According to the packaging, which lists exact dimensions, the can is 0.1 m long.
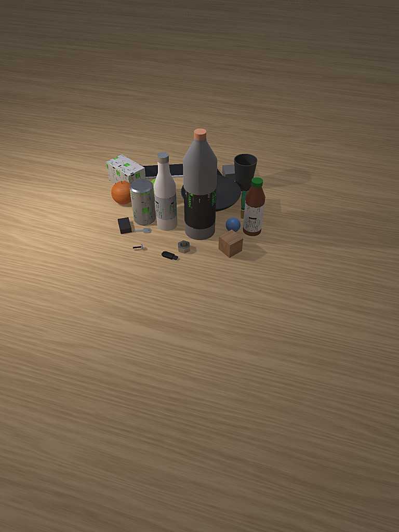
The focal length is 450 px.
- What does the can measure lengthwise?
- 0.1 m
